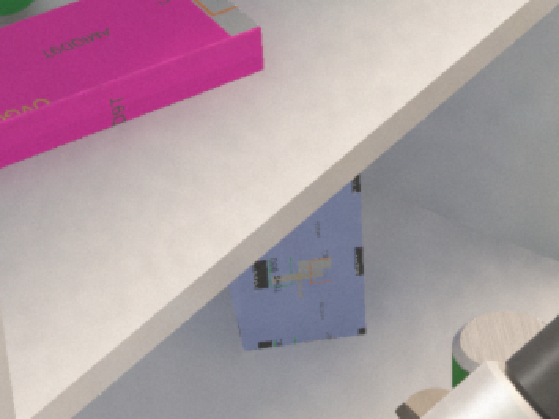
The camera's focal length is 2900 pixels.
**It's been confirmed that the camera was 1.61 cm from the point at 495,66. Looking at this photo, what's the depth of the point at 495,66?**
1.61 cm can't be right. It looks like about 1.61 meters.

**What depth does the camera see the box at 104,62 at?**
1.37 meters

